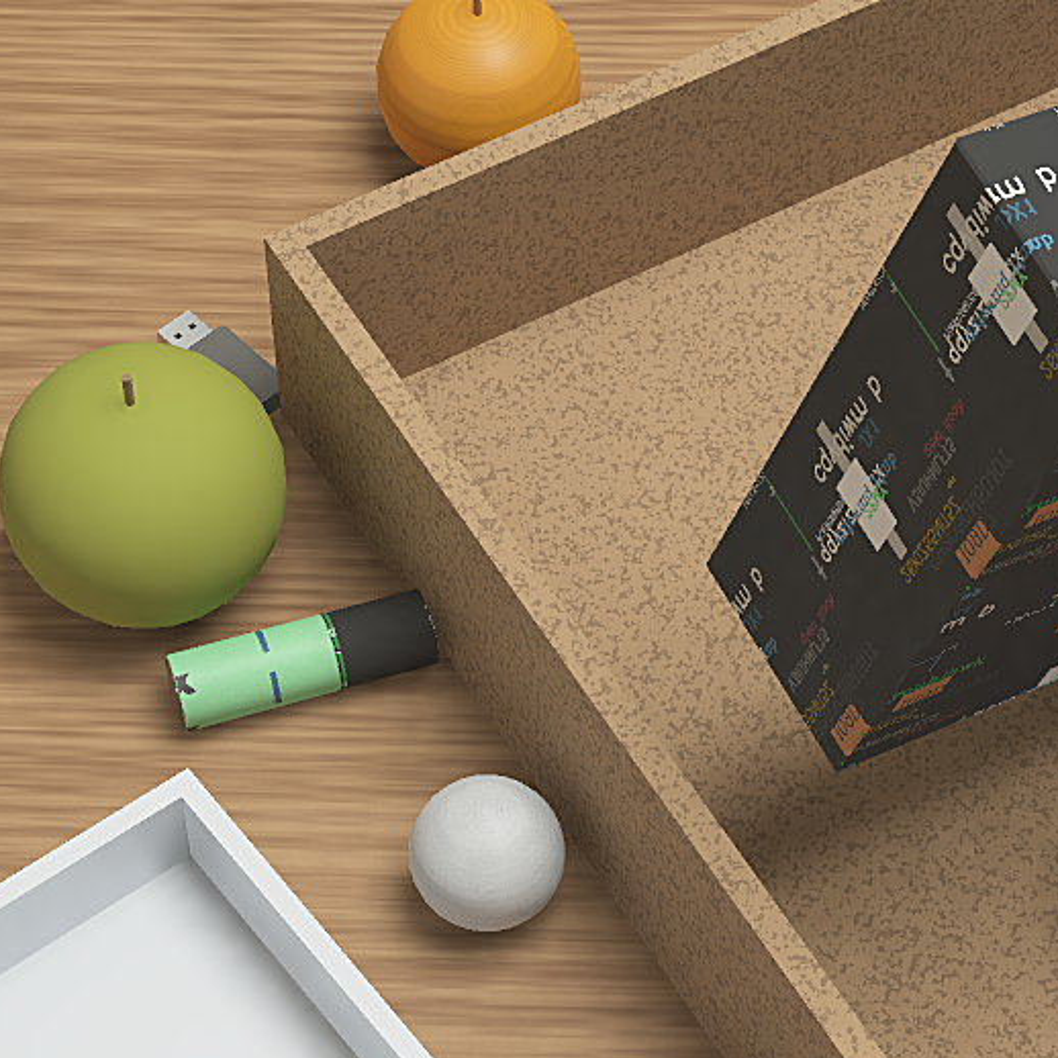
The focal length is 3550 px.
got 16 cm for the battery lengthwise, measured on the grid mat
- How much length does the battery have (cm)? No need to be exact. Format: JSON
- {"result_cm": 16}
